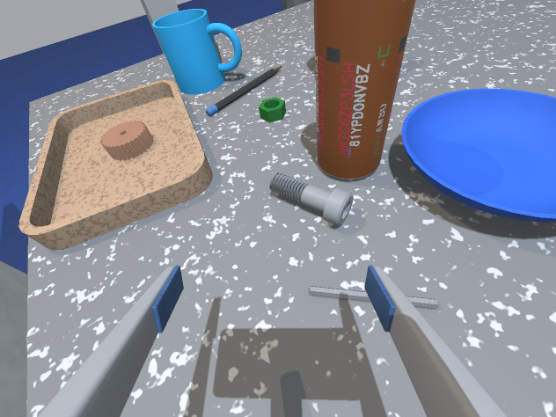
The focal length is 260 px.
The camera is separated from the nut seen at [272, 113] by 276 mm.
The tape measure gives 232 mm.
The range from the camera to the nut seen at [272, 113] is 232 mm.
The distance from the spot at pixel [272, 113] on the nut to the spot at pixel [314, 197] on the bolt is 114 mm.
